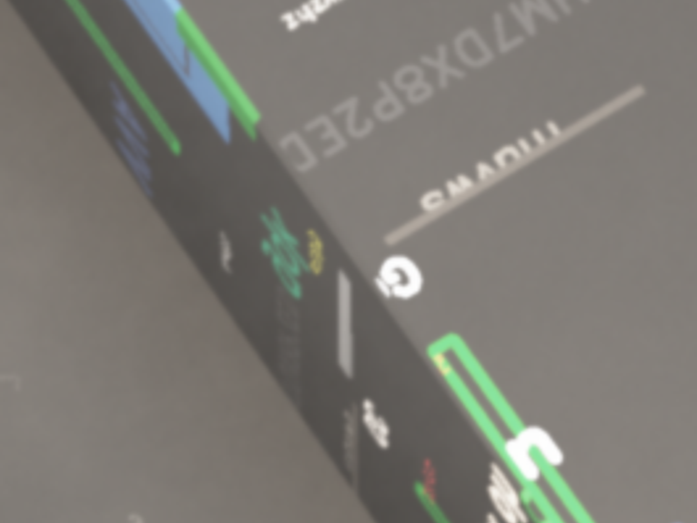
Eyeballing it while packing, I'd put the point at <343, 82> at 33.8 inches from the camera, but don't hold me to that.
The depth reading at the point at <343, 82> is 23.3 inches.
